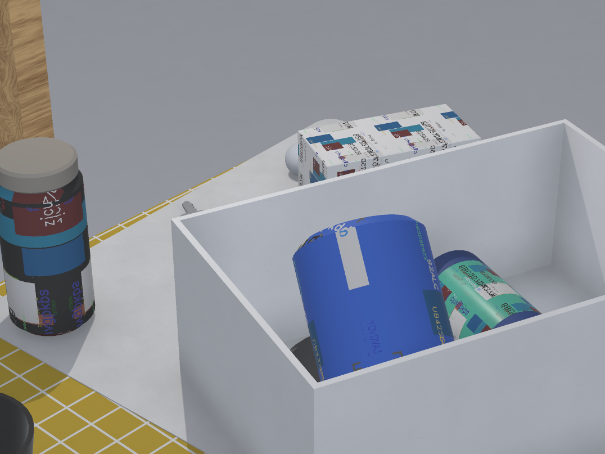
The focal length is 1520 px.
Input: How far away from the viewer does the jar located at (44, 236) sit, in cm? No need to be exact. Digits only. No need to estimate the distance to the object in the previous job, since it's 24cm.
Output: 102
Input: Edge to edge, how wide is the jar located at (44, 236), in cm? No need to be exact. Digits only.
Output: 6
